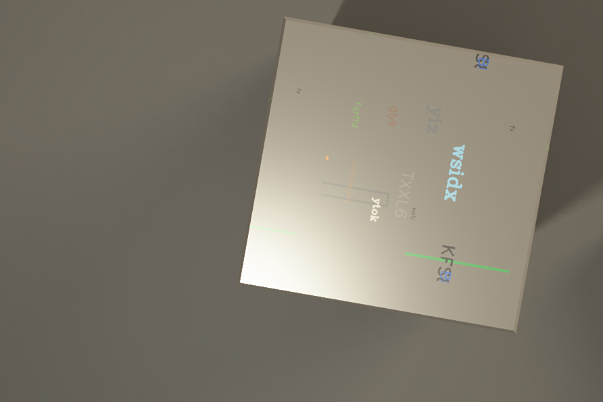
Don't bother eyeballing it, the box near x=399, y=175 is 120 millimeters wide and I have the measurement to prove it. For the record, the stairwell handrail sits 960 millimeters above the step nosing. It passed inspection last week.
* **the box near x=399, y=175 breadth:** 120 millimeters
